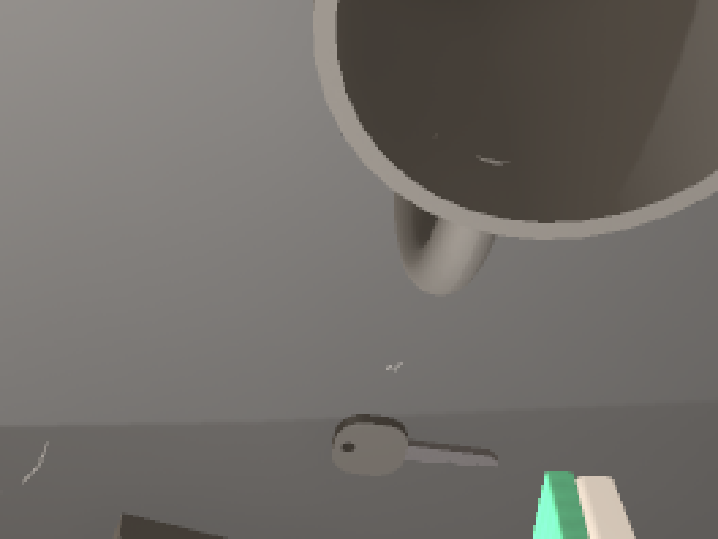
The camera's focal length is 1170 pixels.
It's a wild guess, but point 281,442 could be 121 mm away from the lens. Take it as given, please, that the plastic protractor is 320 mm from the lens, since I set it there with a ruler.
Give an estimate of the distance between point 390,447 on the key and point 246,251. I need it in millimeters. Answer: 79
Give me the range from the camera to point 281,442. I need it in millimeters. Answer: 344
